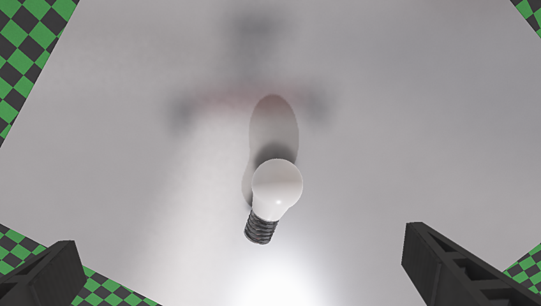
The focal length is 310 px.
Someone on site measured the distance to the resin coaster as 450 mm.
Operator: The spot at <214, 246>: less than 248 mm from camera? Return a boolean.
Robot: True
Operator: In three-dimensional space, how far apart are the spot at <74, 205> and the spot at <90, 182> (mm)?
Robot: Somewhere around 19 mm.
